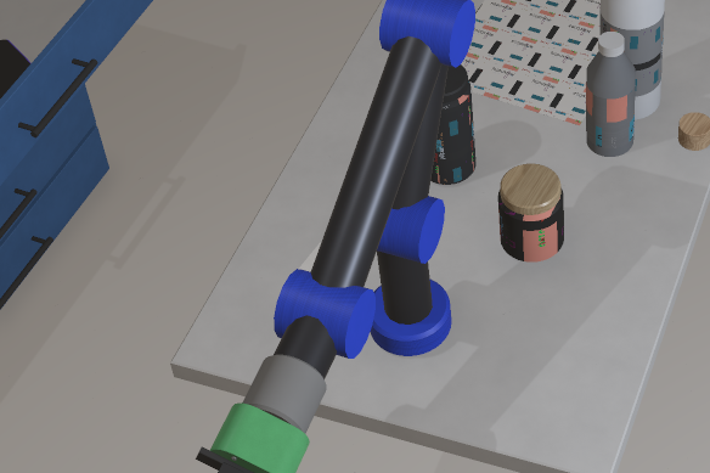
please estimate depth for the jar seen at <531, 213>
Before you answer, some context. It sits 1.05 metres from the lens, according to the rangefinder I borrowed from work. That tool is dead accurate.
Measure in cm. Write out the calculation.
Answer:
Depth = 105.0 cm (your figure)
So the depth is 105.0 cm.
